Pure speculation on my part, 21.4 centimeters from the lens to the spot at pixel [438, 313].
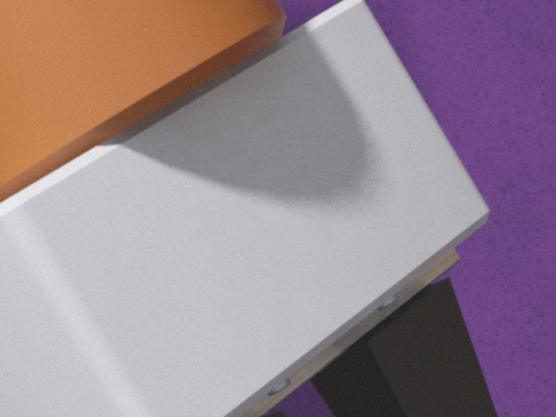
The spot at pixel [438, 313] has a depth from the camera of 39.2 centimeters.
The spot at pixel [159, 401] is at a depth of 32.7 centimeters.
